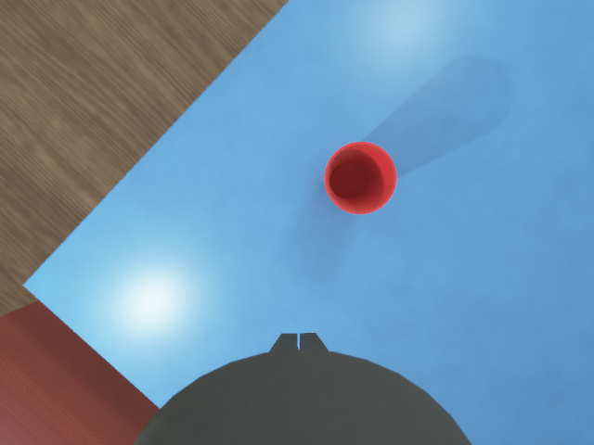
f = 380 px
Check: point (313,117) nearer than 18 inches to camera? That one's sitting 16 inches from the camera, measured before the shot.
Yes
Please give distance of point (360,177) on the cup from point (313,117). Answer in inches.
3.3
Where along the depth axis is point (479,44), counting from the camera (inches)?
15.8
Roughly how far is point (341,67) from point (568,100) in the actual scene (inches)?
9.8
